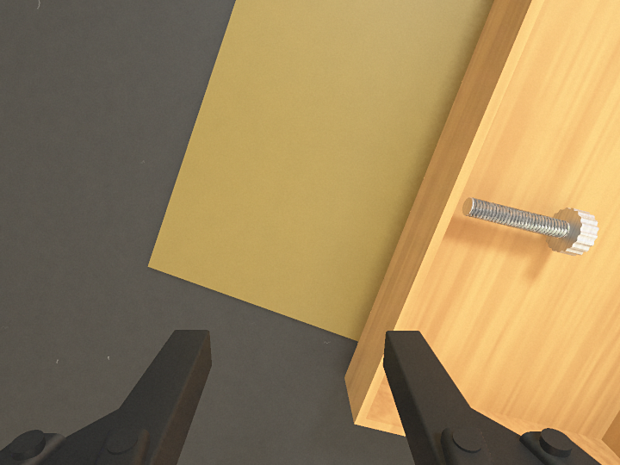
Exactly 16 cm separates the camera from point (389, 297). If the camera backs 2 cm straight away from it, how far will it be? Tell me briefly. It works out to 18 cm.
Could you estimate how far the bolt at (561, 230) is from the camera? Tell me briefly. It's 15 cm away.
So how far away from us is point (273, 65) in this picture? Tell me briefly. The camera is 15 cm from point (273, 65).
